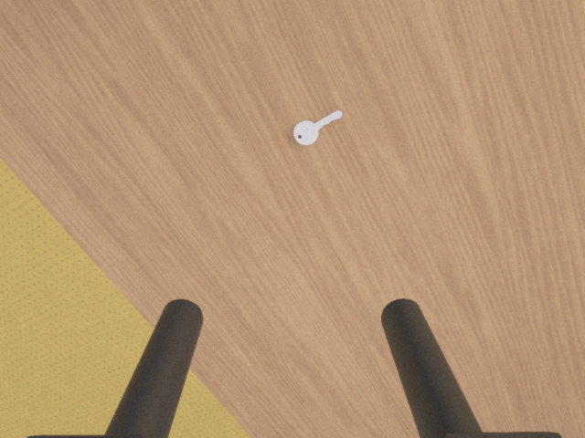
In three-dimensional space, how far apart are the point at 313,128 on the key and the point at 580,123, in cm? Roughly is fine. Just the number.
27
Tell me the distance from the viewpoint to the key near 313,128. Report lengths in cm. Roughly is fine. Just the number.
39
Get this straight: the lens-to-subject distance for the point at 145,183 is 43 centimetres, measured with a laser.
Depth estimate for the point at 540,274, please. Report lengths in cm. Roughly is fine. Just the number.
46
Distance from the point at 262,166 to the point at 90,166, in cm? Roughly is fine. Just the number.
20
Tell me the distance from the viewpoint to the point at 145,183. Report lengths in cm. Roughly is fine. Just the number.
43
